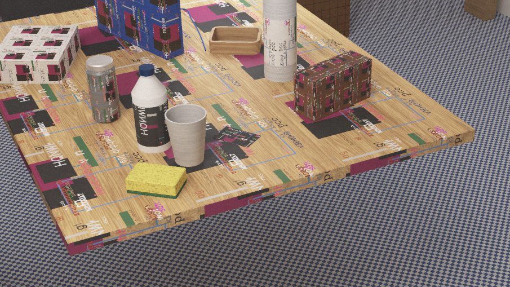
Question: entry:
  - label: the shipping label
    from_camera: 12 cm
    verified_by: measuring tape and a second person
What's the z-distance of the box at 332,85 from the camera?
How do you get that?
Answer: True size ≈ 18.6 cm
Opposite edges: (293, 101), (371, 70)
Apparent size = √((371 - 293)² + (101 - 70)²) = 84 px
Focal length ≈ 880 px
Depth = focal length · true size / apparent size = 880 · 18.6 / 84 = 194.9 cm
